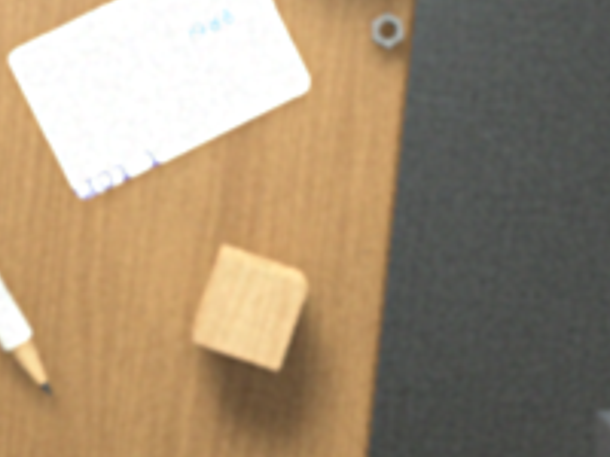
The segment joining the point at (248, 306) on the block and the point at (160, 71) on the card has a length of 8.3 centimetres.
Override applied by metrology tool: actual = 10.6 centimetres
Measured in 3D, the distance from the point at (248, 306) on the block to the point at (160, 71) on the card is 10.6 centimetres.
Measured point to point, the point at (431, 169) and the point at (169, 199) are 113 centimetres apart.
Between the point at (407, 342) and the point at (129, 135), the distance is 117.4 centimetres.
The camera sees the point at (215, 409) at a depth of 45.3 centimetres.
